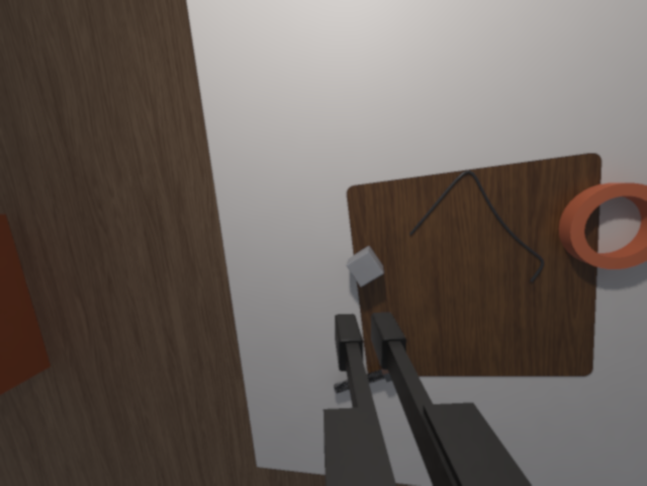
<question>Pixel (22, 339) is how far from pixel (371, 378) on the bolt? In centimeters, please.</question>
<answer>182.7</answer>
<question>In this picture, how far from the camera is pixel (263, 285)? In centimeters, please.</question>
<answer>48.2</answer>
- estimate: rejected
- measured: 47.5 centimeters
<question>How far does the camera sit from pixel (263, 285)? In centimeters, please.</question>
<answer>47.5</answer>
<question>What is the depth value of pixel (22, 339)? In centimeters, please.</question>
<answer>138.4</answer>
